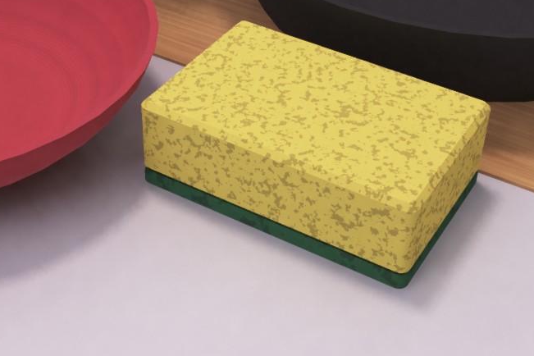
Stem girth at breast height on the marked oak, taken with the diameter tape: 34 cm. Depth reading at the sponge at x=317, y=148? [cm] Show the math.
Physical size ~ 10.9 cm
Opposite edges: (170, 79), (461, 204)
Apparent size = sqrt((461 - 170)**2 + (204 - 79)**2) = 317 px
Focal length ~ 1020 px
Depth = focal length * physical size / apparent size = 1020 * 10.9 / 317 = 35.1 cm
